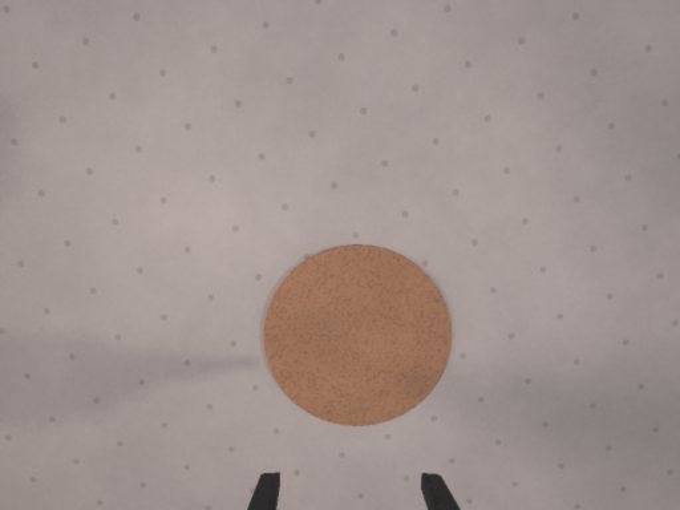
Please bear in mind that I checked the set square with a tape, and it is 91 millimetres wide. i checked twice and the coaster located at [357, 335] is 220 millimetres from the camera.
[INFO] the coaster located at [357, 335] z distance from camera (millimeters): 220
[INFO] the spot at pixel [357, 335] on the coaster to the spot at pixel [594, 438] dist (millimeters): 140
